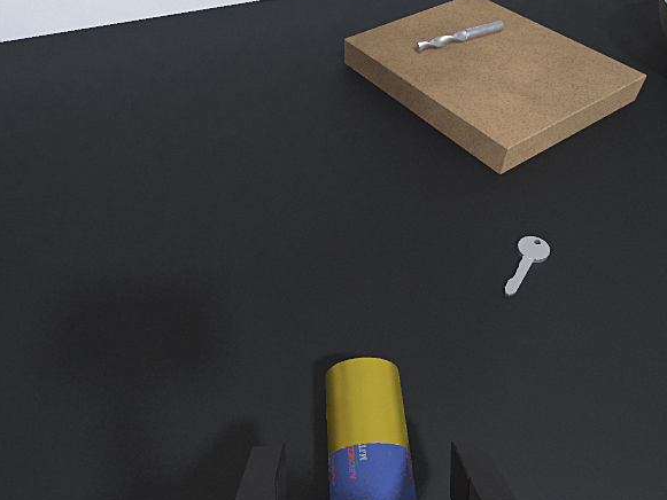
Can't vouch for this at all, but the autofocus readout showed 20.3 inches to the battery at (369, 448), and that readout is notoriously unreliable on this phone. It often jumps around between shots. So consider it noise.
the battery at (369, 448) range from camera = 7.2 inches.
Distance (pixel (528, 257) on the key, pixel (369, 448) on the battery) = 6.1 inches.
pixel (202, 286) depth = 10.9 inches.
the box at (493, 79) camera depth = 14.4 inches.
